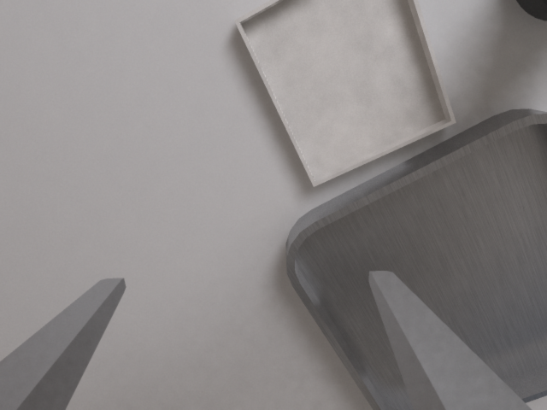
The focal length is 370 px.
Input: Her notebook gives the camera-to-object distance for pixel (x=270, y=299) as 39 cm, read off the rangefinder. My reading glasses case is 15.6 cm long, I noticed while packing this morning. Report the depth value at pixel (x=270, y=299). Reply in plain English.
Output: The range from the camera to pixel (x=270, y=299) is 39 cm.
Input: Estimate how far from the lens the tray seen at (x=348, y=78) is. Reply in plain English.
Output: The tray seen at (x=348, y=78) has a depth from the camera of 30.5 cm.
